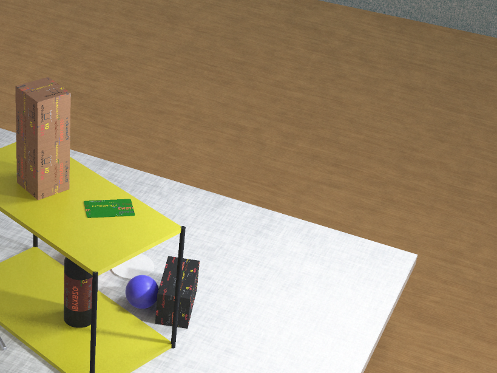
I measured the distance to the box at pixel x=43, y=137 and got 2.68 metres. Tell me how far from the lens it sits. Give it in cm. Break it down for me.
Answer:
Depth = 268.0 cm, as given
Answer: 268.0 cm
